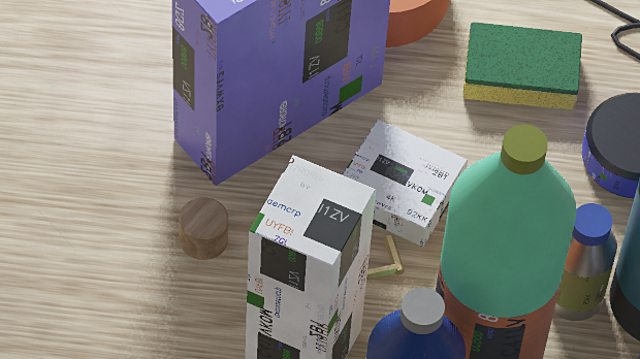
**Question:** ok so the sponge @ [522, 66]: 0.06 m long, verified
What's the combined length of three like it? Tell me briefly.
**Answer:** It works out to 0.18 m.

